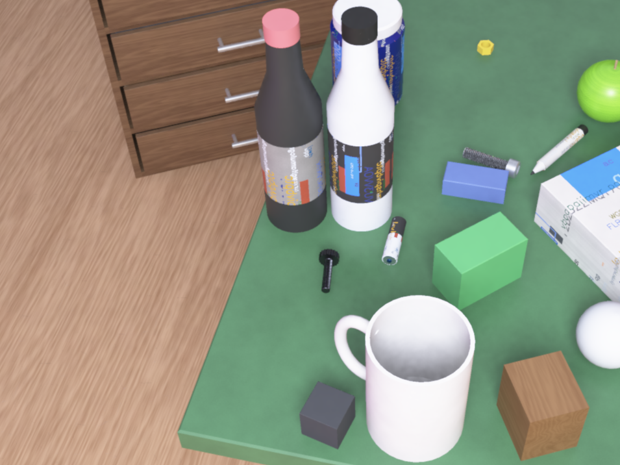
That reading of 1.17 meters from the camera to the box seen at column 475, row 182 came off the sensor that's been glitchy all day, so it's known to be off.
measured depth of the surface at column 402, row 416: 0.734 meters.
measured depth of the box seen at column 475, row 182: 0.951 meters.
